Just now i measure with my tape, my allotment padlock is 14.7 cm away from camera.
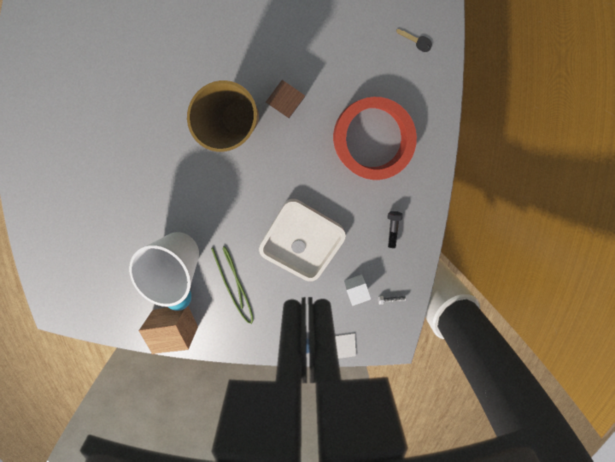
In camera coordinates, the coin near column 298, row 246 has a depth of 42.4 cm.
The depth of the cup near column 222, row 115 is 36.2 cm.
